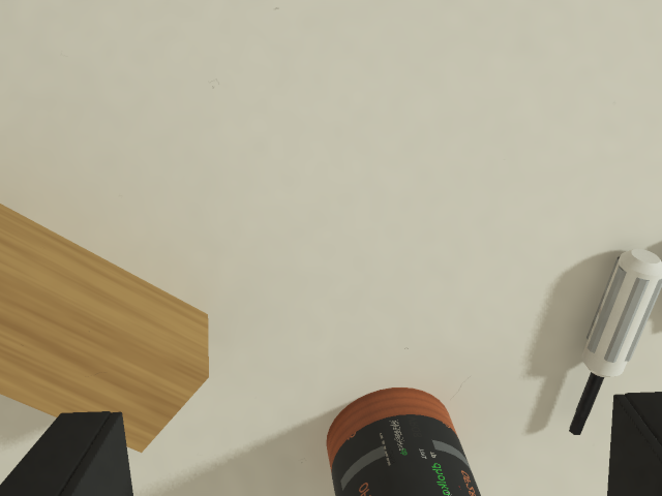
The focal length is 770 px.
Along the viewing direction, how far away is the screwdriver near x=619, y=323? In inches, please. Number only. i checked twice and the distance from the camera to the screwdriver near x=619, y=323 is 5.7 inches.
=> 5.7
